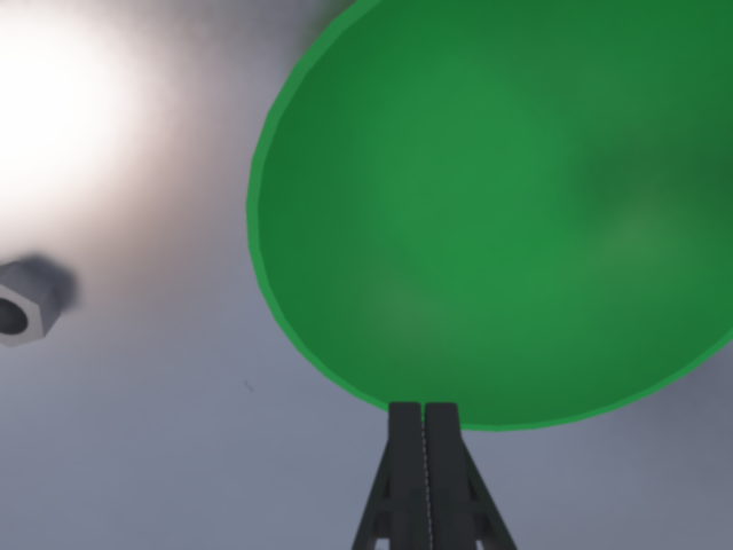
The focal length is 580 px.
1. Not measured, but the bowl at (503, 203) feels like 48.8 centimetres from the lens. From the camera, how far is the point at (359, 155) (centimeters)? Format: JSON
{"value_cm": 17.2}
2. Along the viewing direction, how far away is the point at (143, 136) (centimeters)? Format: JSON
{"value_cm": 17.9}
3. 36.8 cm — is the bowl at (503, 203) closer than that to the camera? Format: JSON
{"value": true}
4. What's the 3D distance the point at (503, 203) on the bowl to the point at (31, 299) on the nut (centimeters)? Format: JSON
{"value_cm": 16.1}
